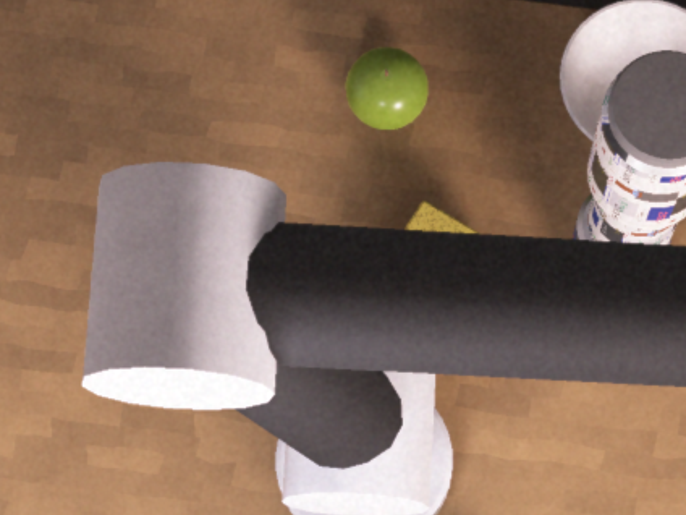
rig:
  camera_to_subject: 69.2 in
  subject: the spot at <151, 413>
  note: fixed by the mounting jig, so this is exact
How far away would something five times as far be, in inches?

346

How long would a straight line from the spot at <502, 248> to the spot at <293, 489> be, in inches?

15.6

